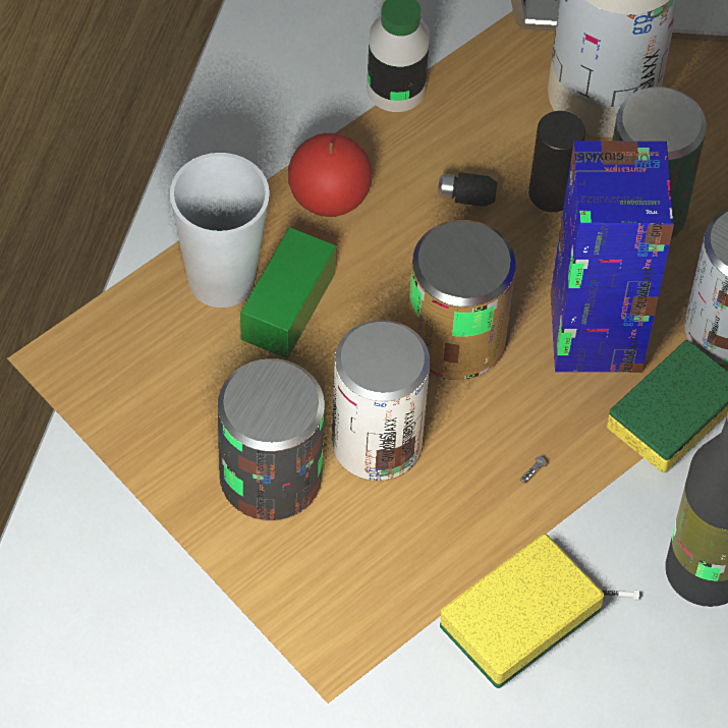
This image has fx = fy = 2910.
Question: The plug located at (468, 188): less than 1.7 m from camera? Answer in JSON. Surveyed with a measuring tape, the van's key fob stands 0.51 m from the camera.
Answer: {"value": false}

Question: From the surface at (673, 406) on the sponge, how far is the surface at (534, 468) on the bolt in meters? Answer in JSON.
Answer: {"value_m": 0.1}

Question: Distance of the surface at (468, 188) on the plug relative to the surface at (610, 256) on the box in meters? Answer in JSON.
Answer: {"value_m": 0.2}

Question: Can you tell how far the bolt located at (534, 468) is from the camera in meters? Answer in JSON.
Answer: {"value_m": 2.1}

